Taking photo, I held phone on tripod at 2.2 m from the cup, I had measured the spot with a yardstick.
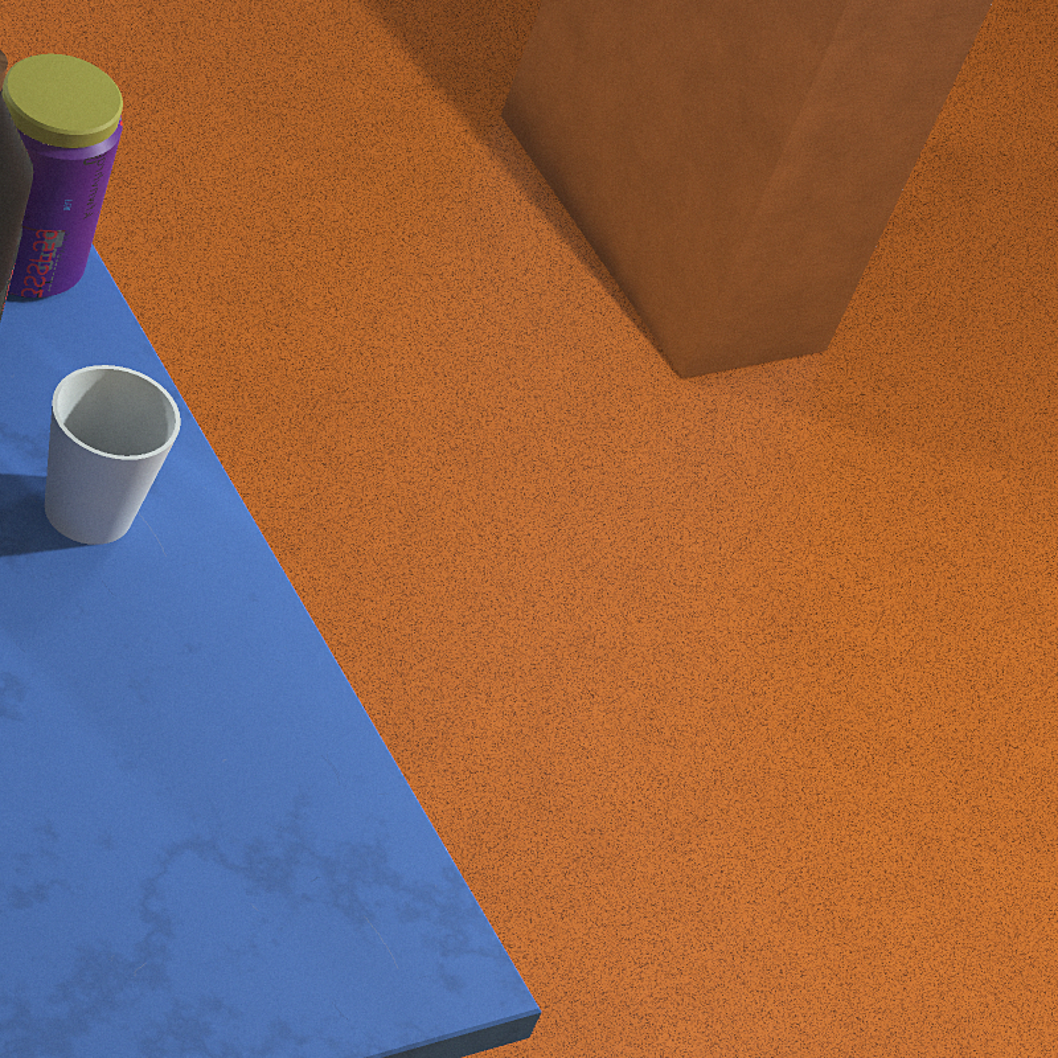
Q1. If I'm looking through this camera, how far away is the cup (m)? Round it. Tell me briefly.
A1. Relative to the camera, the cup sits at a depth of 2.2 m.

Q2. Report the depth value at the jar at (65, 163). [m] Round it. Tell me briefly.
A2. Along the camera's viewing axis, the jar at (65, 163) is 2.2 m out.

